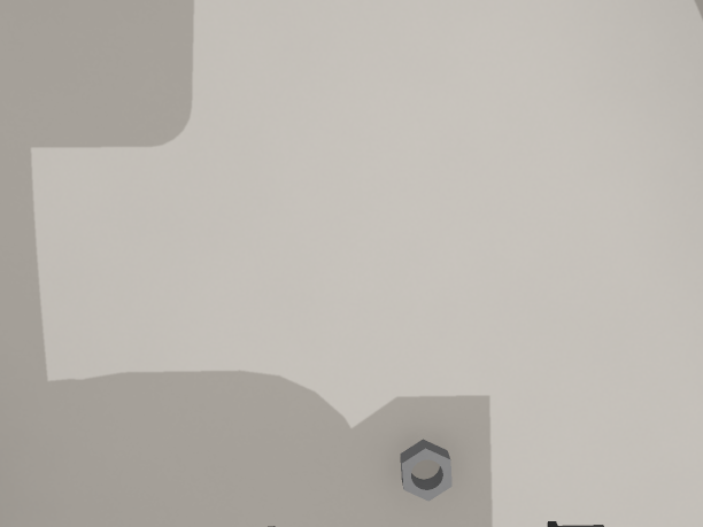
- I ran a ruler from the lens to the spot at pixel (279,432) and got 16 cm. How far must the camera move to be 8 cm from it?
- 8 cm
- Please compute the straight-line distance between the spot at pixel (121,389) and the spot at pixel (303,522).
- approximately 4.5 cm
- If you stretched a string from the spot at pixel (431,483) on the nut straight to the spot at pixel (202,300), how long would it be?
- approximately 5.7 cm
